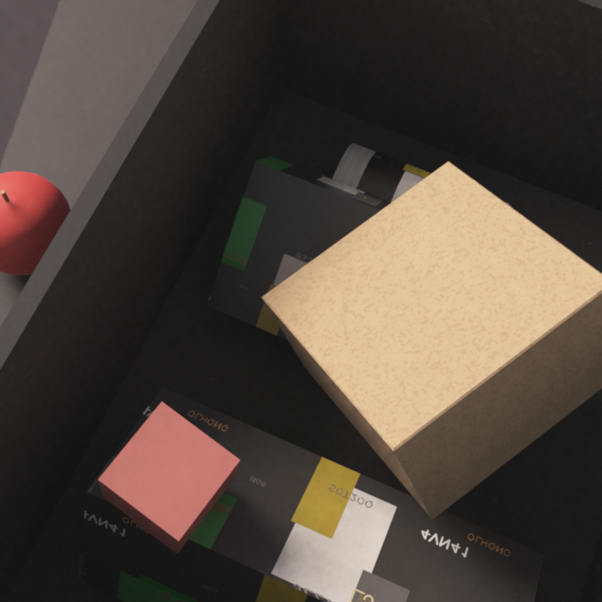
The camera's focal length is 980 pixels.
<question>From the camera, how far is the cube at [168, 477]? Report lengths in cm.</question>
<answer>Approx. 41.1 centimetres</answer>
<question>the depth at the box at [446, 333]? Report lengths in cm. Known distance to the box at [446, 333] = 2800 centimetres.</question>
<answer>It looks closer to 42 centimetres, so I'd double-check that 2800 centimetres.</answer>
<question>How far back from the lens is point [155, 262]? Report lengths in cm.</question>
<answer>Approx. 53.8 centimetres</answer>
